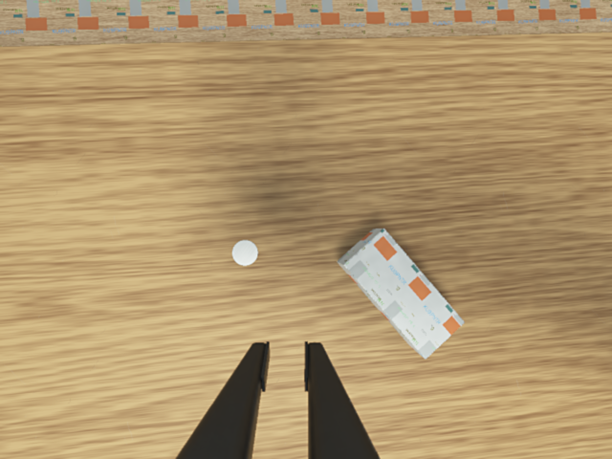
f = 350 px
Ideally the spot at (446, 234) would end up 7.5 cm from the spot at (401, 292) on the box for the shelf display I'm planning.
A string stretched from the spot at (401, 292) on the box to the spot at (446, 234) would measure 9.3 cm.
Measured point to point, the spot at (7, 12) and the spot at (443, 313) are 161.4 cm apart.
